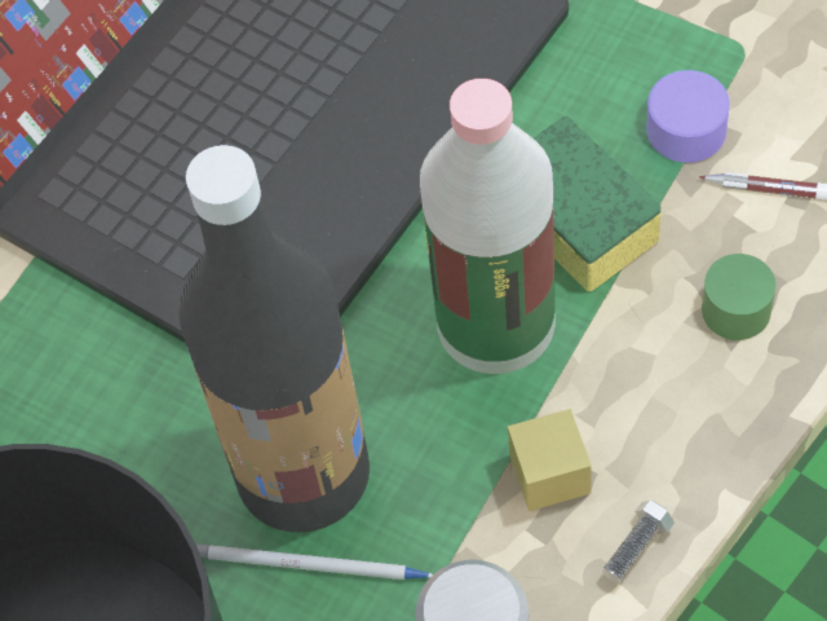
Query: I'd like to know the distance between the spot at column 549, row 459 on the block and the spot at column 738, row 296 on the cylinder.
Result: Roughly 14.9 centimeters
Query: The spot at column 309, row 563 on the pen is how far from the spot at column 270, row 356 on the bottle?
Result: Roughly 19 centimeters
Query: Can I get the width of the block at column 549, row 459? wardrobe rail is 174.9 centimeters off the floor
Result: Roughly 3.9 centimeters
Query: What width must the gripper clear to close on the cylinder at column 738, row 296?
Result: Roughly 3.9 centimeters
